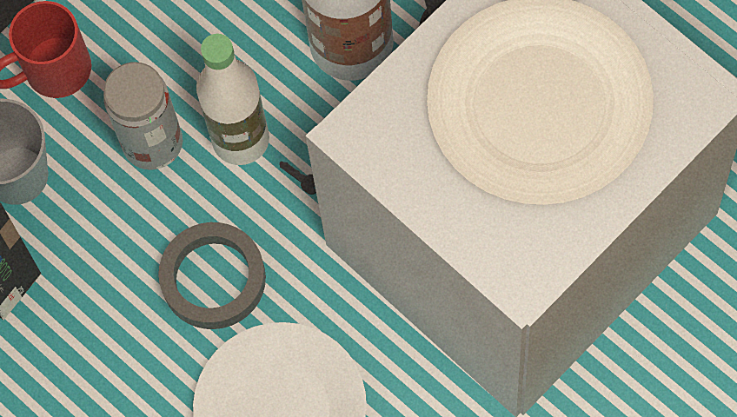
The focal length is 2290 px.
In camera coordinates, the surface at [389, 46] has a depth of 238 centimetres.
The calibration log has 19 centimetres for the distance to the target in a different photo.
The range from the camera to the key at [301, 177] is 236 centimetres.
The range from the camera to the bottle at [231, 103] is 223 centimetres.
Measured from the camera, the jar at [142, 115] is 224 centimetres away.
